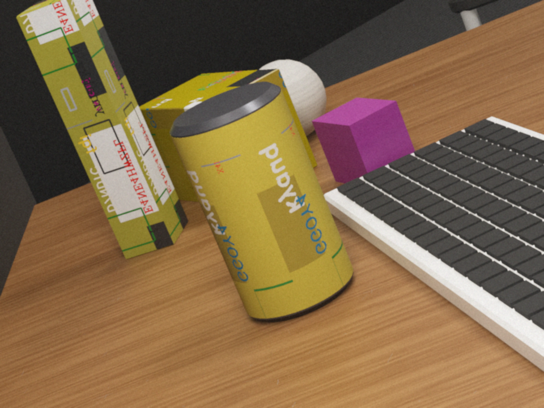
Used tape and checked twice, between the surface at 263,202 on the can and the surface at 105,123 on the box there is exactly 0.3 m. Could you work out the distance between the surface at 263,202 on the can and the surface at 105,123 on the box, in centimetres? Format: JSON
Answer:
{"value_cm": 30}
